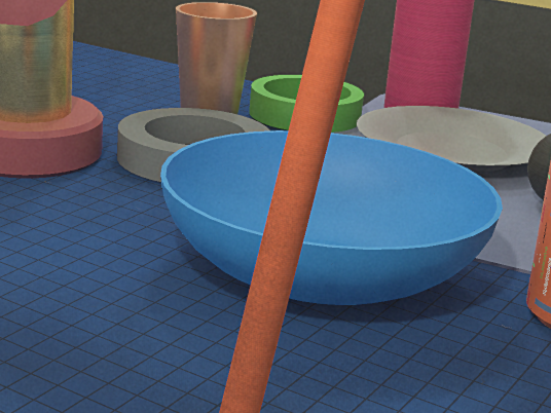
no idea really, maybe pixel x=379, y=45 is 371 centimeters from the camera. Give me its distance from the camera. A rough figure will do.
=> 434 centimeters
